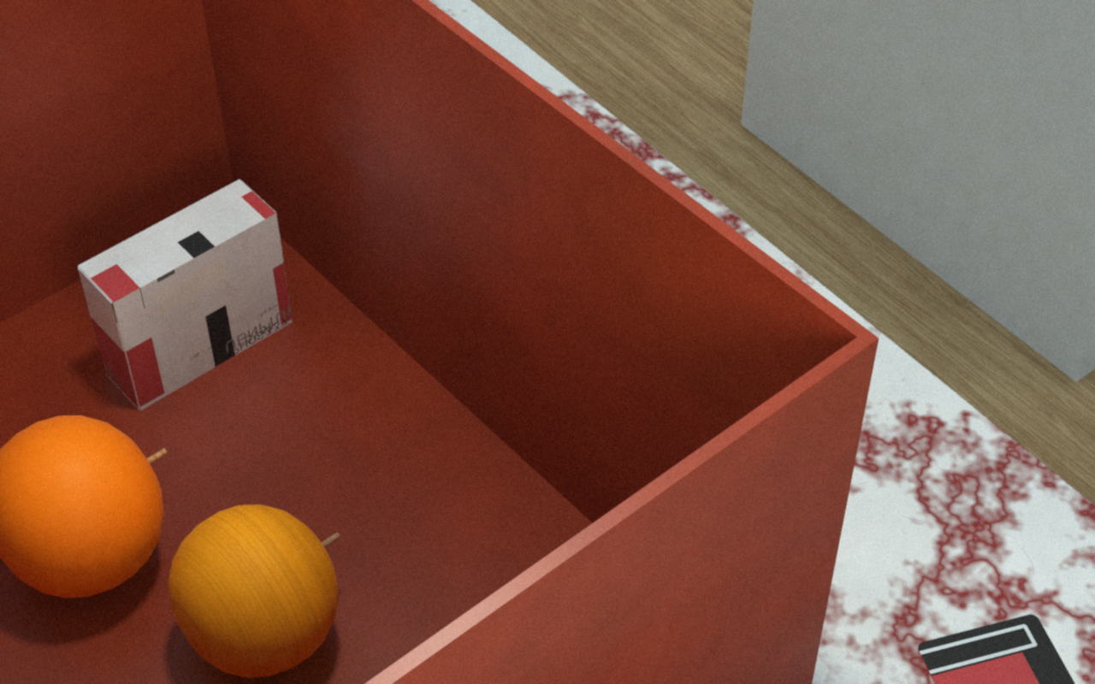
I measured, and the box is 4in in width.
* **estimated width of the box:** 4in
